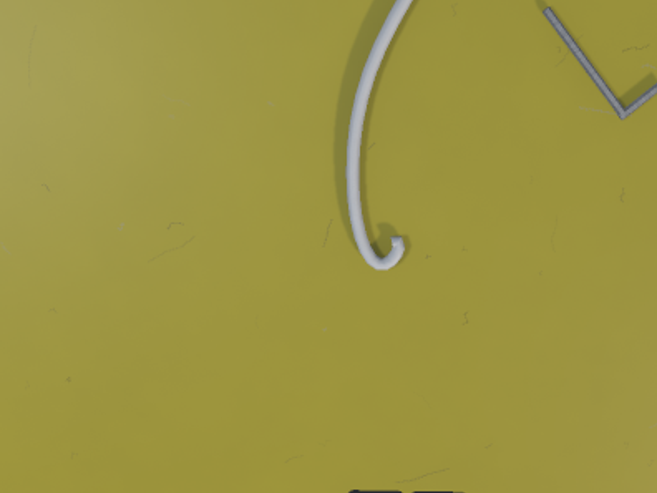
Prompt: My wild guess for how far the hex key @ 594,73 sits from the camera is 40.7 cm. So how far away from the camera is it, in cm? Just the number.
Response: 34.4

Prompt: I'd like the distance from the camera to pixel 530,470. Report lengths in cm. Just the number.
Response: 40.9

